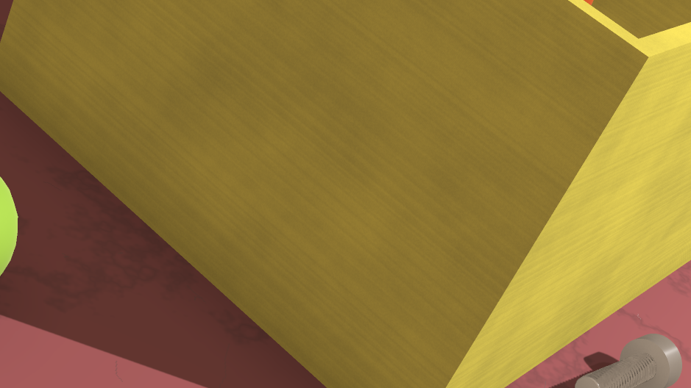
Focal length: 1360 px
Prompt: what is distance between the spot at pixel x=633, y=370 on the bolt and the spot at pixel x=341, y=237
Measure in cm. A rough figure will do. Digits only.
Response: 20

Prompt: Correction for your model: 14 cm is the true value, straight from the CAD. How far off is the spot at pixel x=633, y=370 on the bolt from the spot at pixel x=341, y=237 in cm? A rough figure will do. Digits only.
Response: 14

